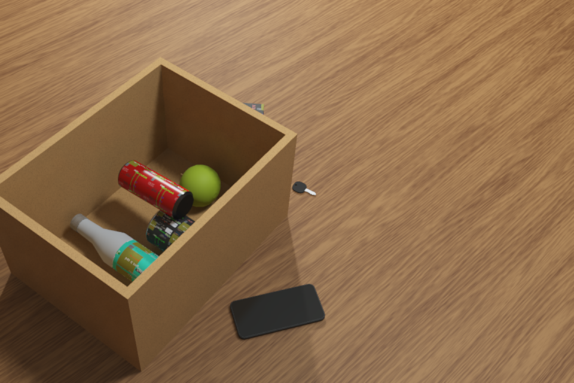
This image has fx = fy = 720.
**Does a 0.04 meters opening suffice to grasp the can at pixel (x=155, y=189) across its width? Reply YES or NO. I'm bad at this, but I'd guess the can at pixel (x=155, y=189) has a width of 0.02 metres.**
NO

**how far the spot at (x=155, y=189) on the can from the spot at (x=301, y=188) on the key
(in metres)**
0.31

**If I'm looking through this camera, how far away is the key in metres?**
1.39

